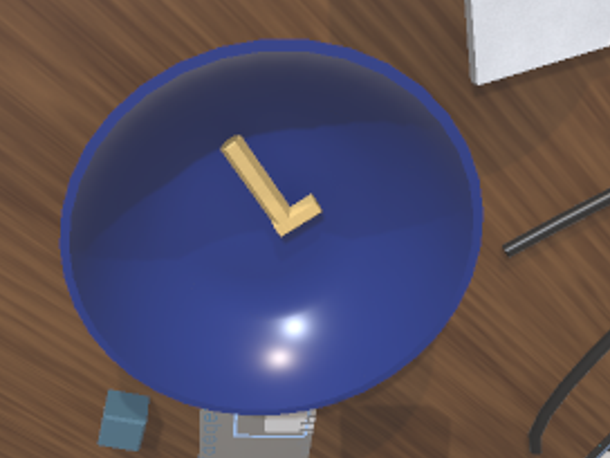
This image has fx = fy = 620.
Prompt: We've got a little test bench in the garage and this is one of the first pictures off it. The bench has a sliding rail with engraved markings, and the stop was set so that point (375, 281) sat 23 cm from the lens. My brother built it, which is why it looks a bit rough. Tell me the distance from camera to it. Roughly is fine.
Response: 23 cm.

